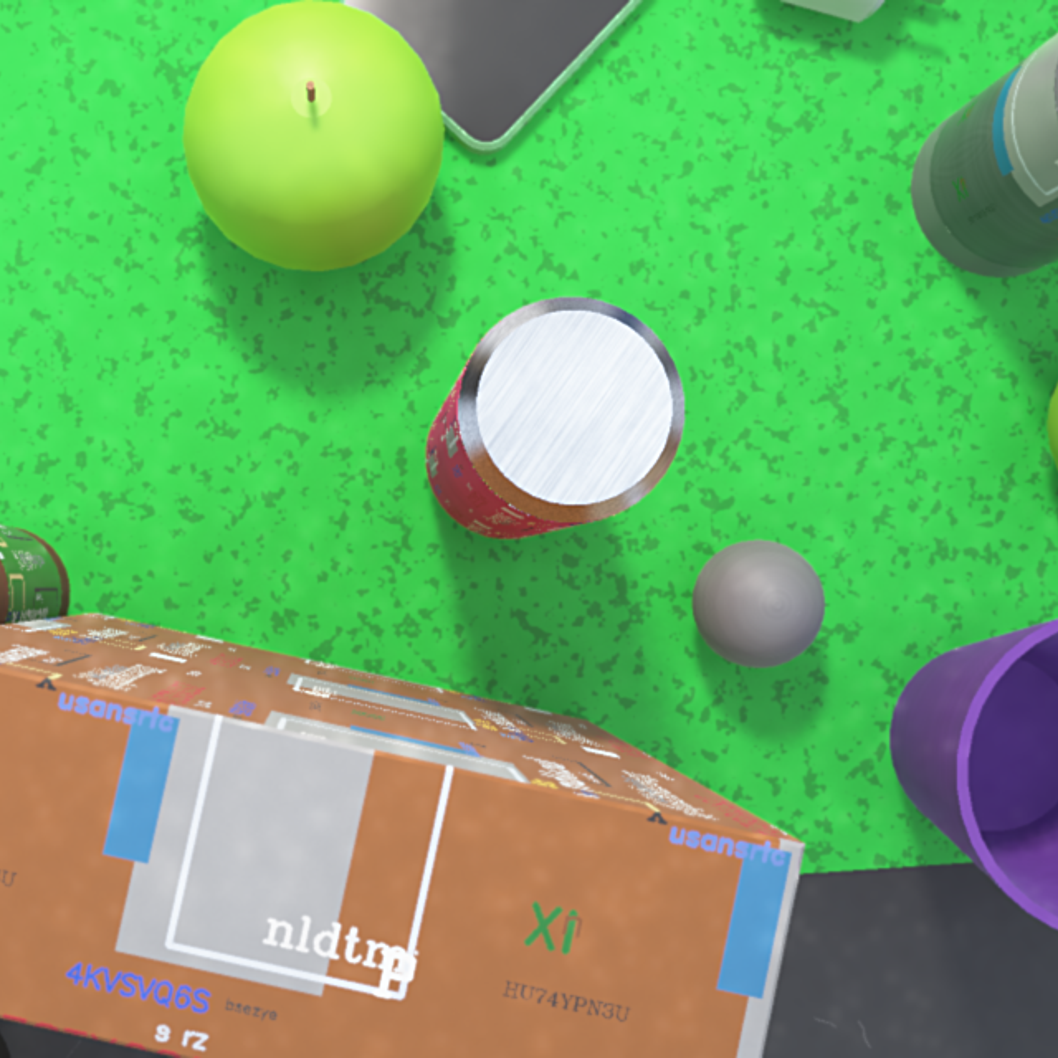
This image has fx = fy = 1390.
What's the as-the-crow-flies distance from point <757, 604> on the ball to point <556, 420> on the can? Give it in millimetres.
Approx. 128mm.

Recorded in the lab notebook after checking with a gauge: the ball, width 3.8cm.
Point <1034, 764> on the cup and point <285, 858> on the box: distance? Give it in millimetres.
Approx. 308mm.

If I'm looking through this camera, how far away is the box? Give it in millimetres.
Approx. 235mm.

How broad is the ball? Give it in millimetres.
38mm.

